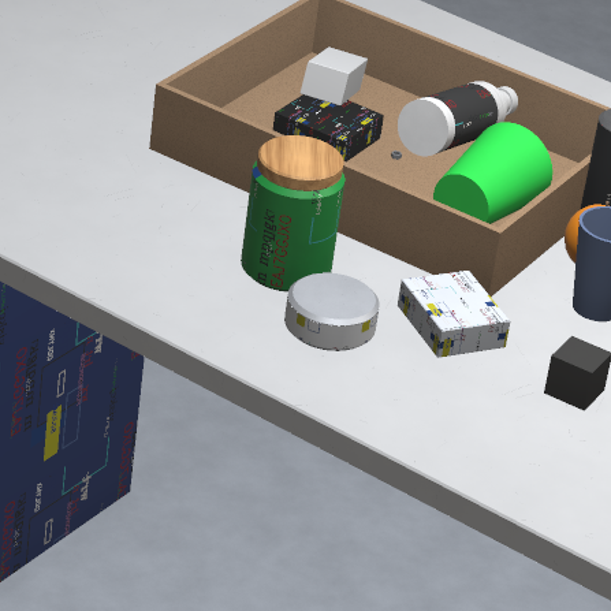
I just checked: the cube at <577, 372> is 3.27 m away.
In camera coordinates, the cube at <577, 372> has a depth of 3.27 m.
